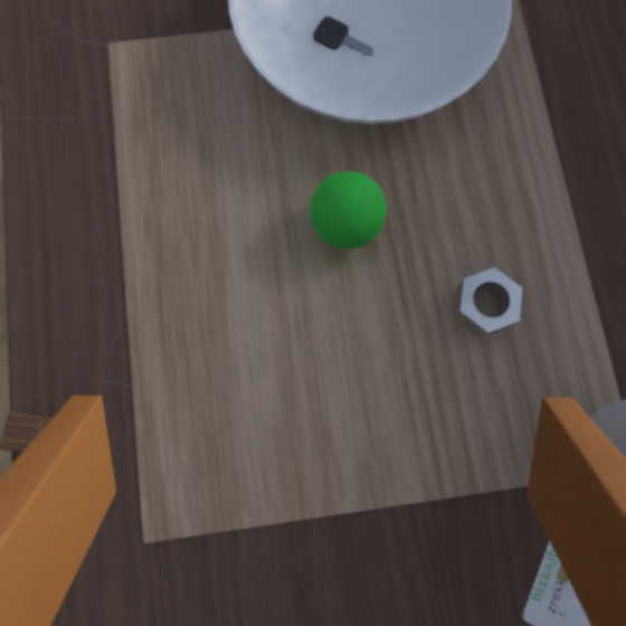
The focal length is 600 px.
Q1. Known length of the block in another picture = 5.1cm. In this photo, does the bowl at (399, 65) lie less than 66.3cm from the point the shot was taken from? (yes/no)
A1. yes

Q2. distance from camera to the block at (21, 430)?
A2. 36.4cm

